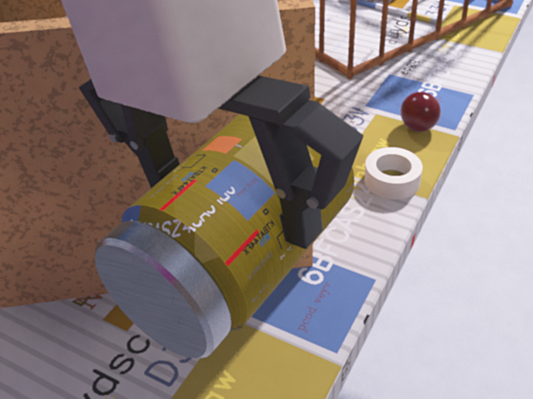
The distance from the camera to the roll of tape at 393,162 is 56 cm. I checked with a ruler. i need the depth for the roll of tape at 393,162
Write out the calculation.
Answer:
Distance = 56.0 cm (as stated)
Answer: 56.0 cm
